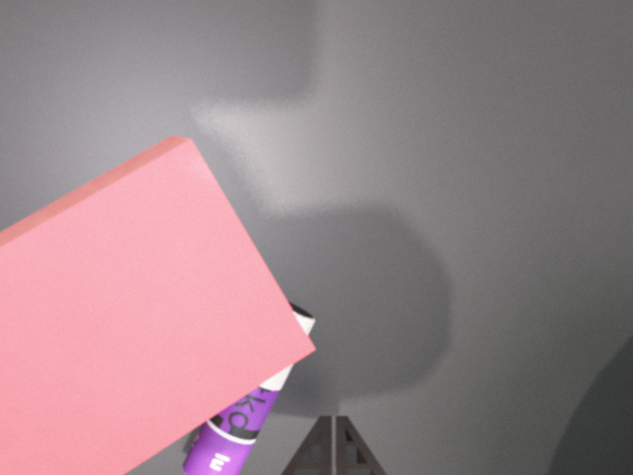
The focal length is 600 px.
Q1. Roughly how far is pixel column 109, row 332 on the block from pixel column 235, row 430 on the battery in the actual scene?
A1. 6.7 cm

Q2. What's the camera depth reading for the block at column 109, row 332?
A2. 9.4 cm

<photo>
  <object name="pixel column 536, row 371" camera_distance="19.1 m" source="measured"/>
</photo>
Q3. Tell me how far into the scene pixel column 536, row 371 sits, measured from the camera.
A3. It looks closer to 19.1 cm, so I'd double-check that 19.1 m.

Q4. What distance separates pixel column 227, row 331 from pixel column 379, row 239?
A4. 7.7 cm

